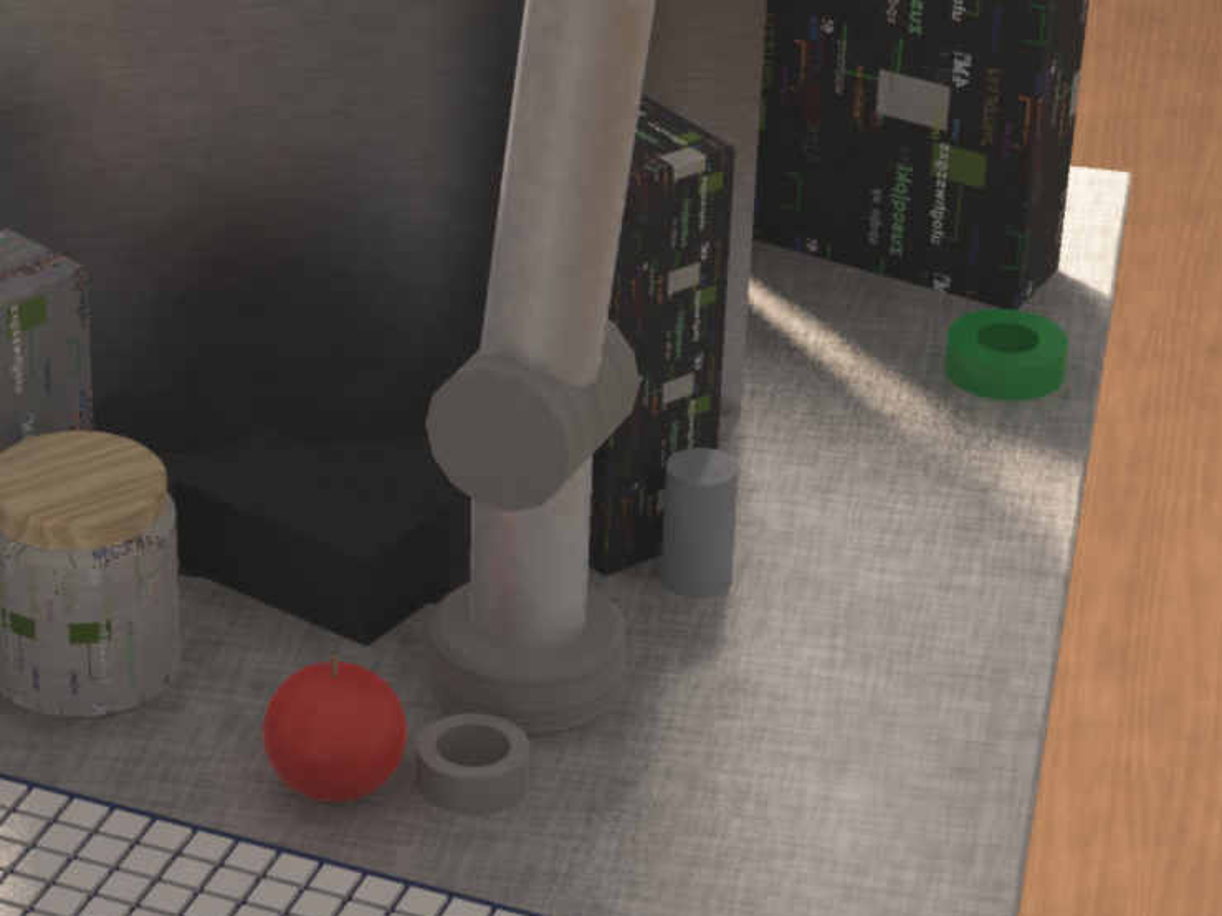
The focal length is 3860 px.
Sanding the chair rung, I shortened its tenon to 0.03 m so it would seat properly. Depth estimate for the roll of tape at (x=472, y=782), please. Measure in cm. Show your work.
Real size ≈ 4.7 cm
Opposite edges: (417, 764), (528, 764)
Apparent size = 528 − 417 = 111 px
Depth = focal length × real size / apparent size = 3860 × 4.7 / 111 = 163.4 cm
